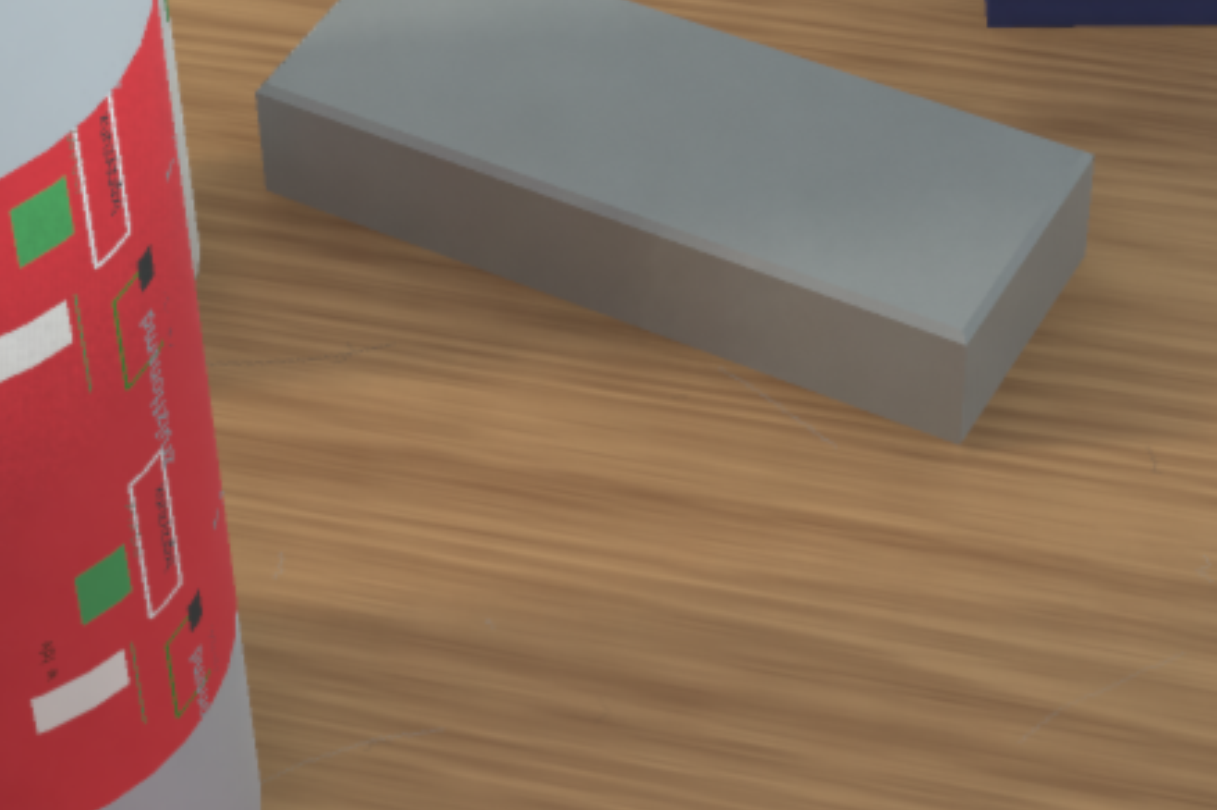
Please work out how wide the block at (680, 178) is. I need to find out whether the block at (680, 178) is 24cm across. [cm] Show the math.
Depth ≈ 61.8 cm
Endpoints: (618, 316), (722, 32)
Size in the image = sqrt((722 - 618)^2 + (316 - 32)^2) = 302 px
Focal length ≈ 3830 px
Physical size = depth * size in the image / focal length = 61.8 * 302 / 3830 = 4.9 cm
